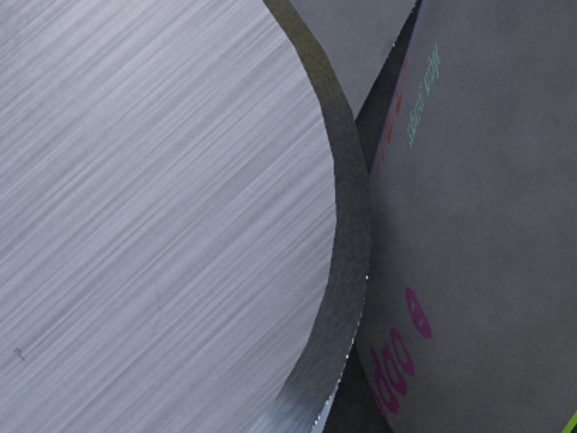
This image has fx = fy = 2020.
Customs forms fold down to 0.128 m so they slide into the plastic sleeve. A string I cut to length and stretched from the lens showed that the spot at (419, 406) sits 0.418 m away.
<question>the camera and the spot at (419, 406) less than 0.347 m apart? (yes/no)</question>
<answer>No</answer>
